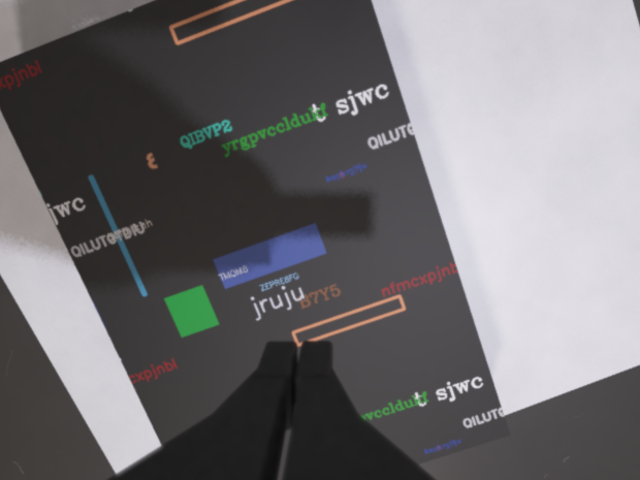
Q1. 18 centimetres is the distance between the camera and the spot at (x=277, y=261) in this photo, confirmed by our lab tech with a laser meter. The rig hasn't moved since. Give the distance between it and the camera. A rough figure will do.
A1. 18 centimetres.

